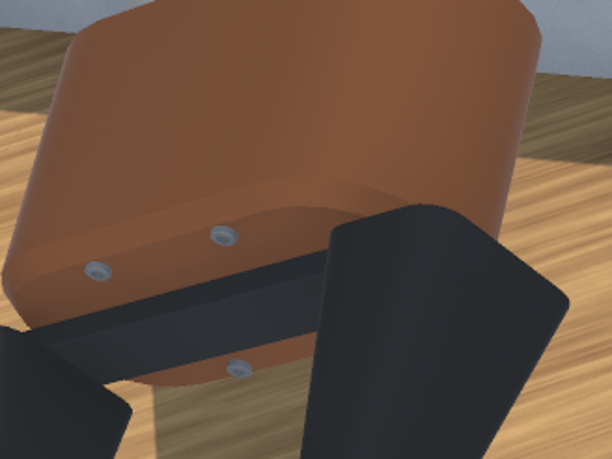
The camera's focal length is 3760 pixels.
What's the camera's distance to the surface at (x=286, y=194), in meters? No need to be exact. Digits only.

0.67

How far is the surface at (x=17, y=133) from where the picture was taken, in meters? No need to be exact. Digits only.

1.25

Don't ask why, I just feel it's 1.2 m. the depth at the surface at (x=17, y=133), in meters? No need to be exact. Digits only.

1.25

